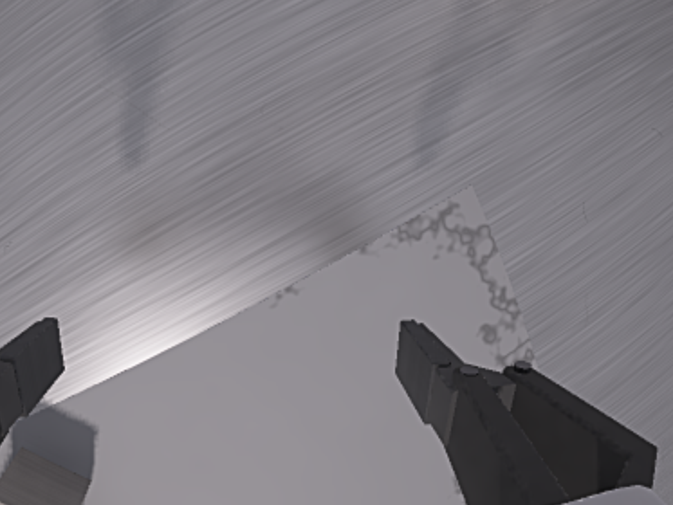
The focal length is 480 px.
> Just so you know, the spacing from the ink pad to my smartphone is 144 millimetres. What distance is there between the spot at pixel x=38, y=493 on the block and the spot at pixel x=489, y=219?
around 251 millimetres
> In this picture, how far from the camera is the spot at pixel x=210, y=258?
around 194 millimetres
